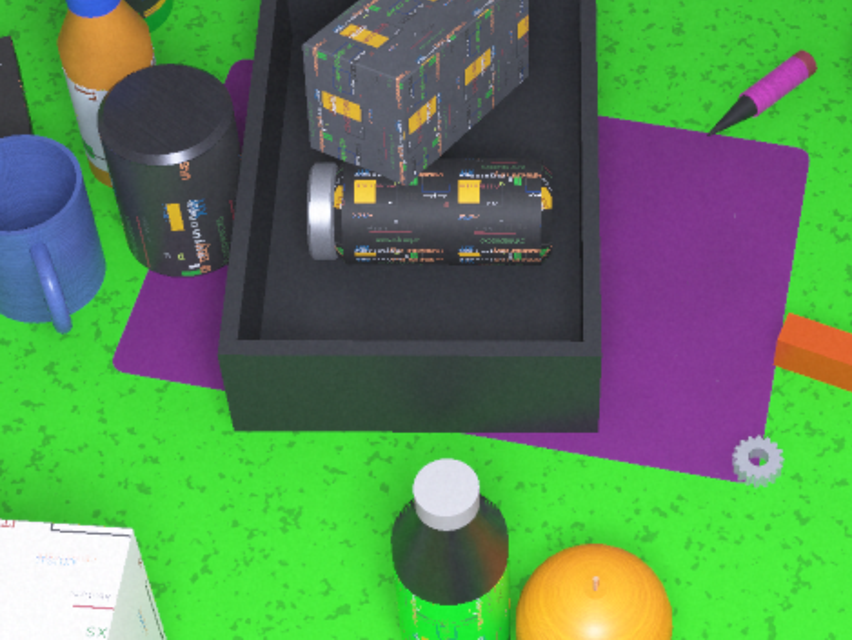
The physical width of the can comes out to 7.1 centimeters.
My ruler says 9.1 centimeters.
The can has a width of 9.1 centimeters.
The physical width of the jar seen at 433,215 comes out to 7.1 centimeters.
